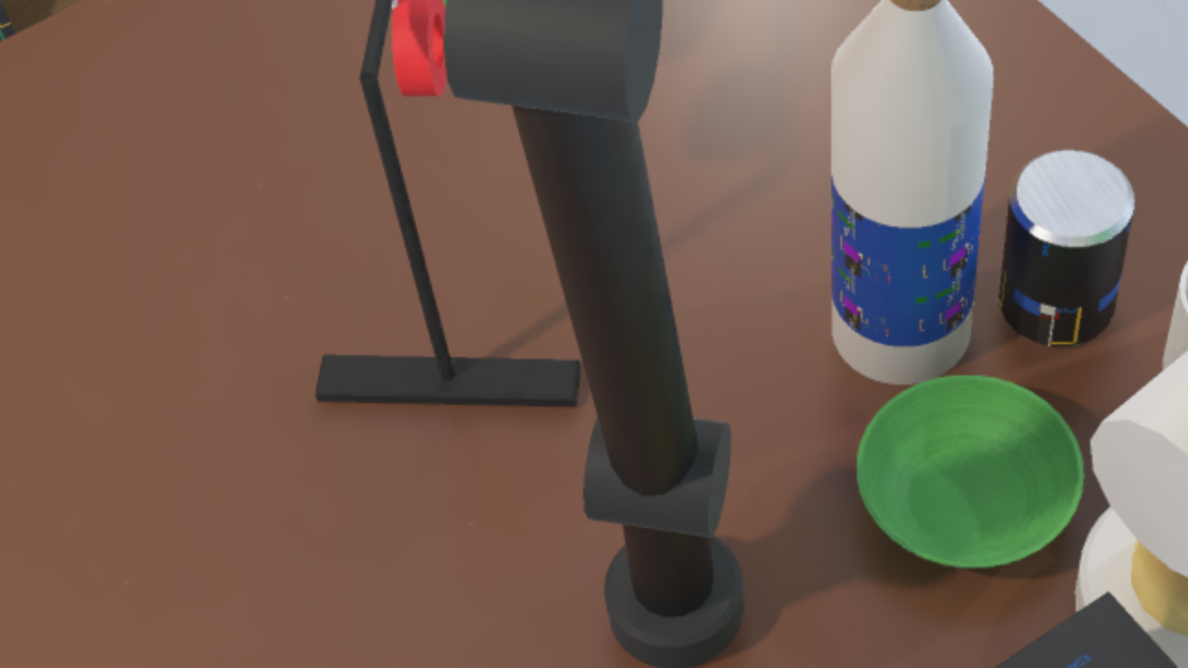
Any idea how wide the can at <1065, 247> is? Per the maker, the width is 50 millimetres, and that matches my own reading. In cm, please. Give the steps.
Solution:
Physical size ≈ 5.0 cm (as stated)
So the width is 5.0 cm.
